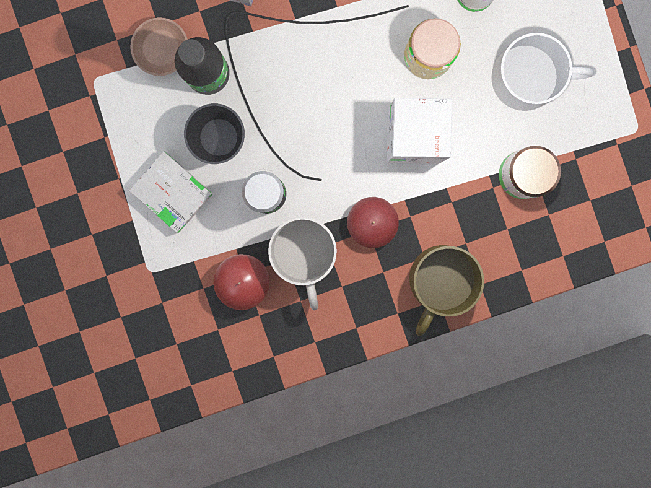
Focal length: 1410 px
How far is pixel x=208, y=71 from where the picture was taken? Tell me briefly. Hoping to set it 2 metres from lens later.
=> Looks like 1.76 metres.
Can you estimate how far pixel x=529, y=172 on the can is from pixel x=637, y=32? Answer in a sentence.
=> The distance is about 0.91 metres.
